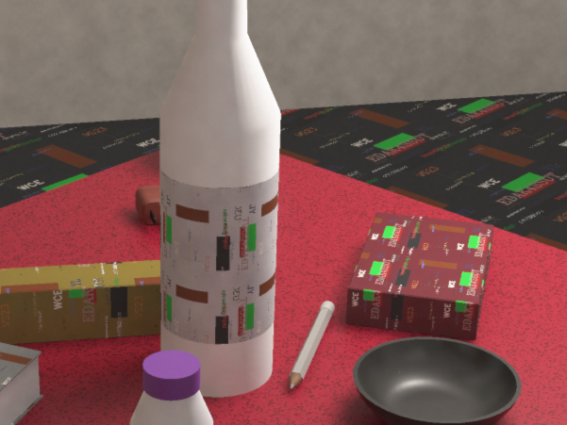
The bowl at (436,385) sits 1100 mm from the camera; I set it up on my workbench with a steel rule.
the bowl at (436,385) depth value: 1100 mm
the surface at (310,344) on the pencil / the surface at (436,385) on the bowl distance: 109 mm
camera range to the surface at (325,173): 1502 mm
